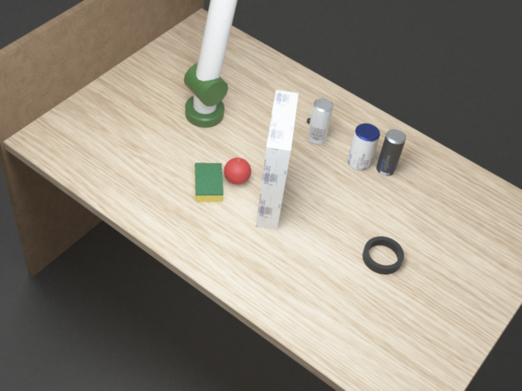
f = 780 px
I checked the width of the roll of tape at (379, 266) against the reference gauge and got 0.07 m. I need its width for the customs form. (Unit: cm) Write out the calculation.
Physical span ≈ 7.0 cm, as given
There's nothing to calculate: the width is 7.0 cm.
